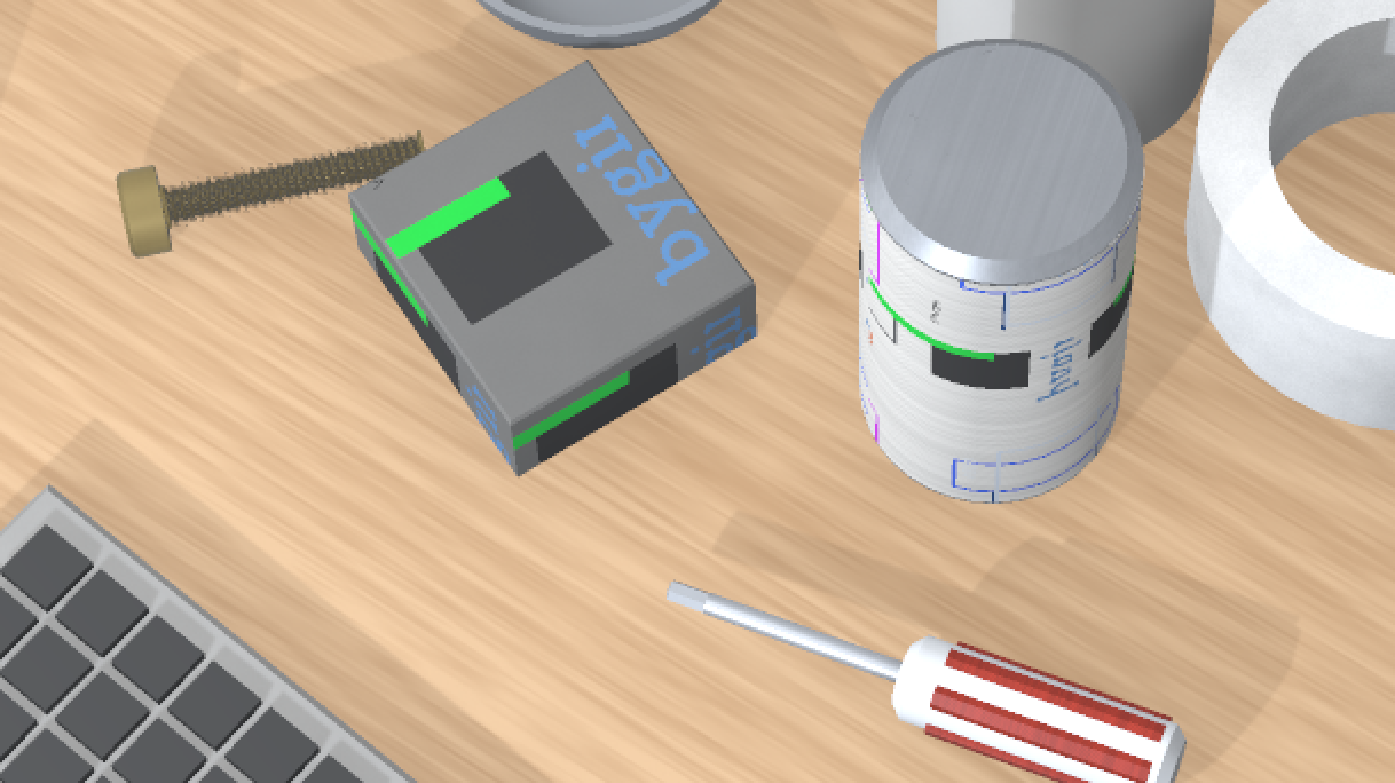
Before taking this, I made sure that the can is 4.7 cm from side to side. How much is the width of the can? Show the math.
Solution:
Actual size = 4.7 cm (your figure)
So the width is 4.7 cm.
